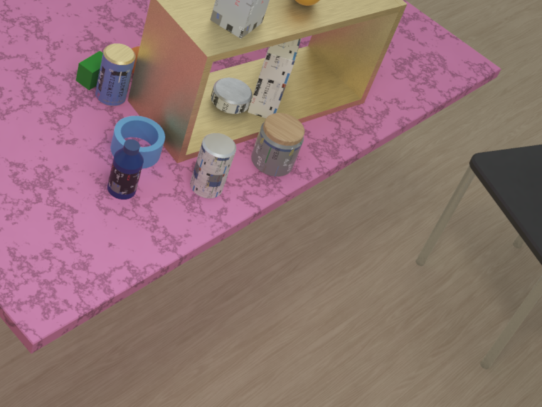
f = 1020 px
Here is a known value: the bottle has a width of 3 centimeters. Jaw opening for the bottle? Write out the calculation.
Actual size = 3.0 cm (as stated)
No estimate is needed, so the answer is 3.0 cm.
